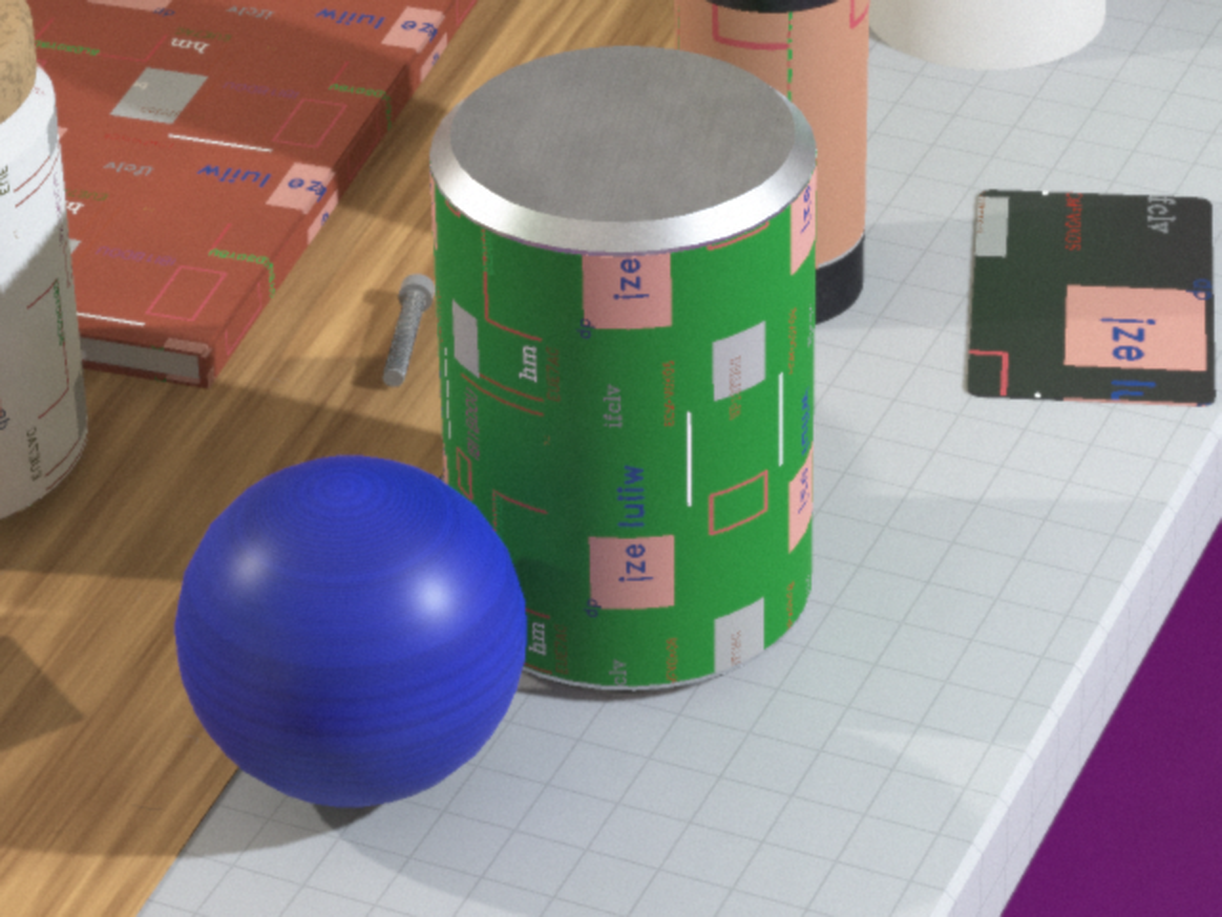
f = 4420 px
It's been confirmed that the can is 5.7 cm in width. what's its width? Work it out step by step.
Real size = 5.7 cm (from the question)
Answer: 5.7 cm
